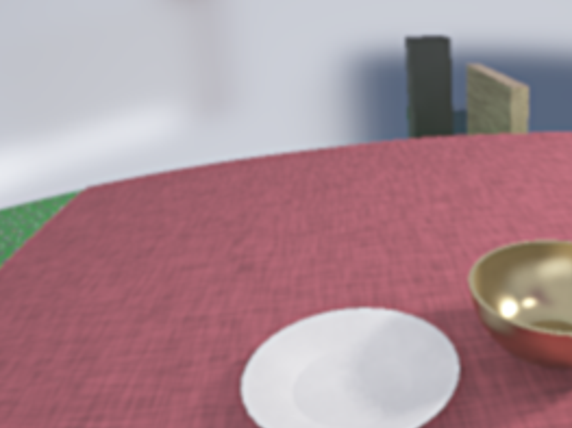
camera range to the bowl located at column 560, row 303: 16.3 inches
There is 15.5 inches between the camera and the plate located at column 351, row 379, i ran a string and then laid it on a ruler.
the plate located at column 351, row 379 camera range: 15.5 inches
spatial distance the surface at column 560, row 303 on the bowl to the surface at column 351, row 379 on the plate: 7.9 inches
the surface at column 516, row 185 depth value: 28.9 inches
